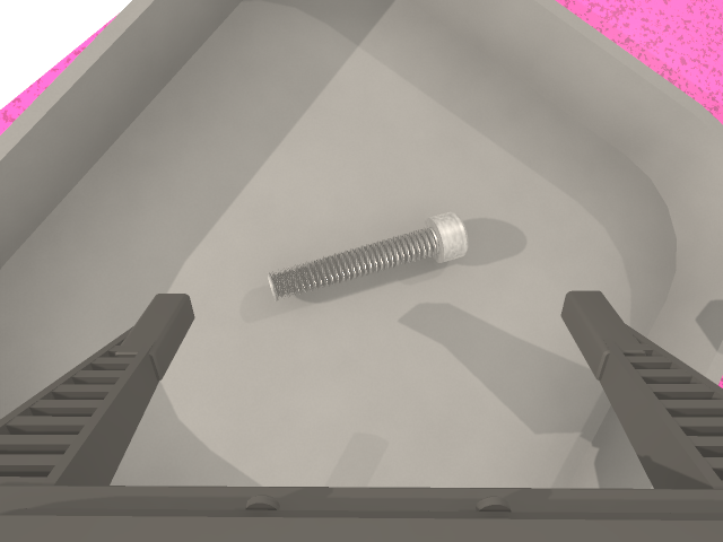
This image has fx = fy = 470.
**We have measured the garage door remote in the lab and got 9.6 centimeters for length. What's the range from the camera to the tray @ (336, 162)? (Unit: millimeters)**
198 mm

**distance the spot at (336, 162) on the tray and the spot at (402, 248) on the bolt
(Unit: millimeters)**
49 mm

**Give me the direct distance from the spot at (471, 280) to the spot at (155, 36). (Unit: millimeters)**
151 mm

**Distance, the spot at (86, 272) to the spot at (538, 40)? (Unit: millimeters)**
199 mm

